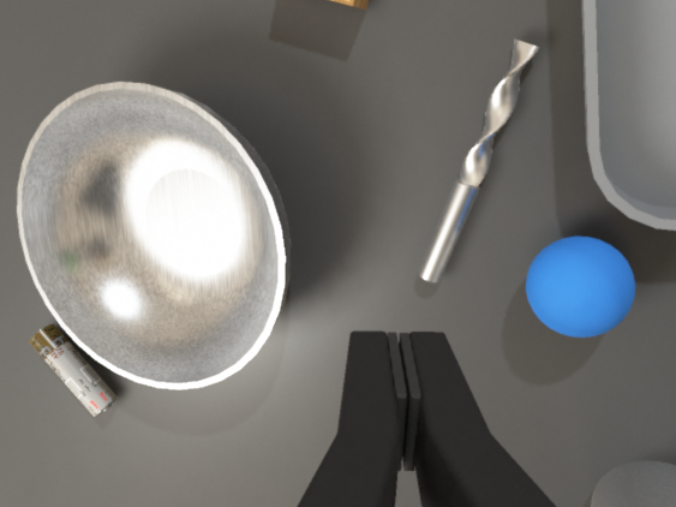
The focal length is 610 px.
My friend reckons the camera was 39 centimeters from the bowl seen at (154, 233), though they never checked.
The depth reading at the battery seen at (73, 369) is 38.8 centimeters.
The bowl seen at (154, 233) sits 34.9 centimeters from the camera.
